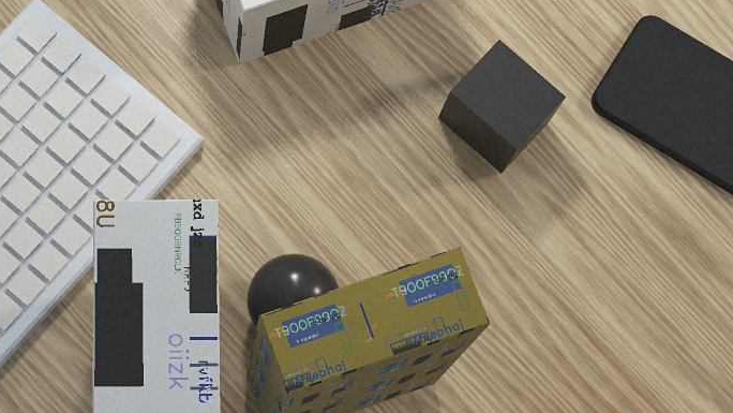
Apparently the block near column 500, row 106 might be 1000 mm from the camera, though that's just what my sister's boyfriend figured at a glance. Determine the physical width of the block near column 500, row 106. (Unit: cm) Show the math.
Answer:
Distance from the camera: about 92.1 cm
Edge pixels: (465, 75), (535, 136)
Size in the image = sqrt((535 - 465)^2 + (136 - 75)^2) = 93 px
Focal length: about 1670 px
True size = distance from the camera * size in the image / focal length = 92.1 * 93 / 1670 = 5.1 cm
